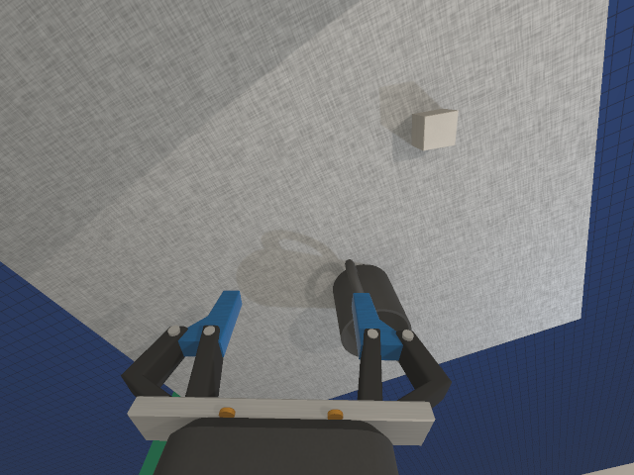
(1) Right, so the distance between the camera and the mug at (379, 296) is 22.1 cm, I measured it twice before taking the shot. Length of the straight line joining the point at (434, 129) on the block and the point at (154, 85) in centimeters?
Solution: 19.5 cm
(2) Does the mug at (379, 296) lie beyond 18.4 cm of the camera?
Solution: yes
